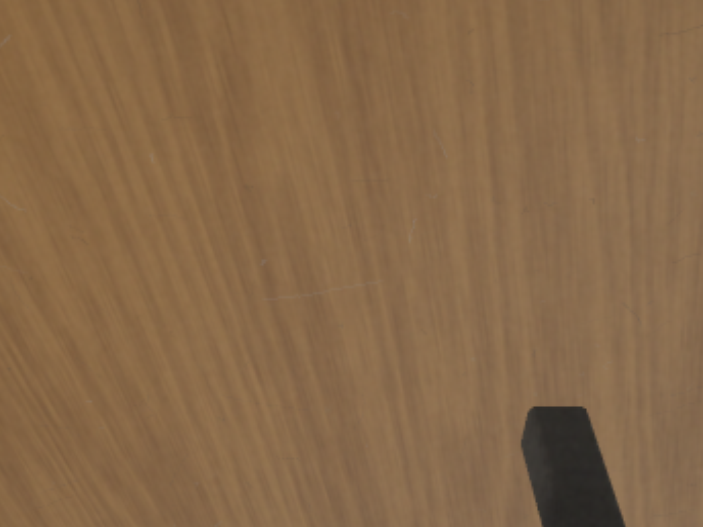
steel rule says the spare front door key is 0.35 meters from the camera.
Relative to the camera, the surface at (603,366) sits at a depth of 0.32 meters.
